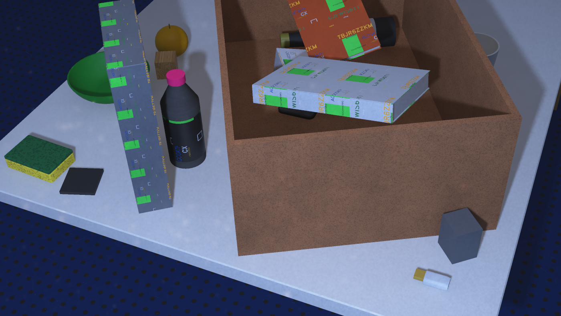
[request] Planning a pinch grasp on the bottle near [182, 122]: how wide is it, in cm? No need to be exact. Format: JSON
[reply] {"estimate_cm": 6}
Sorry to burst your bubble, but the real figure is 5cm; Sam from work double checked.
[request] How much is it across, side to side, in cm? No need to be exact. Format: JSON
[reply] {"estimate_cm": 5}
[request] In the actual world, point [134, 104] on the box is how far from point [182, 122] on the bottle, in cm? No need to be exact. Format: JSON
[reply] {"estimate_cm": 13}
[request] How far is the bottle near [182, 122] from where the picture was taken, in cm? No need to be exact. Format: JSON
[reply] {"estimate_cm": 96}
